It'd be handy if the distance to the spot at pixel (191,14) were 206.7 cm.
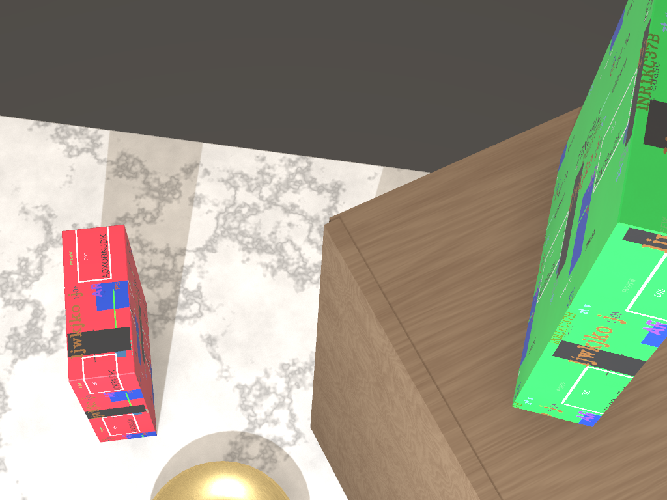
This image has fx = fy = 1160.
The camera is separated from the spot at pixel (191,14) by 240.7 cm.
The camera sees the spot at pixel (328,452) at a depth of 124.7 cm.
